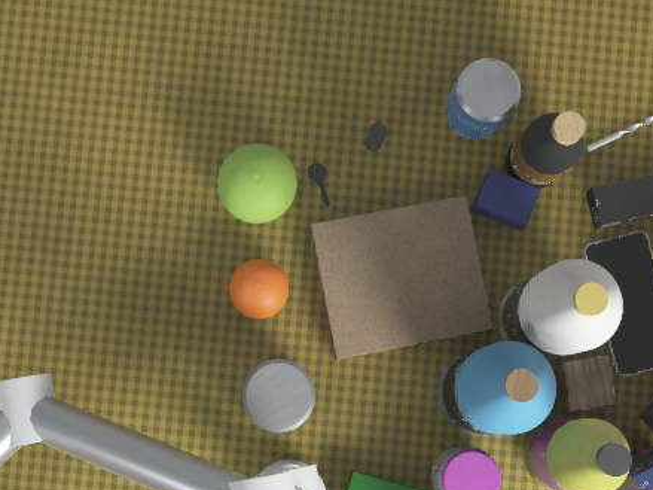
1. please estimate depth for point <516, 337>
The distance from the camera to point <516, 337> is 1.82 m.
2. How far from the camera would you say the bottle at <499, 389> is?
Measured from the camera, the bottle at <499, 389> is 1.63 m away.
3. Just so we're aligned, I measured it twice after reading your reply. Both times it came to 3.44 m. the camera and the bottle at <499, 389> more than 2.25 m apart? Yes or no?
Yes
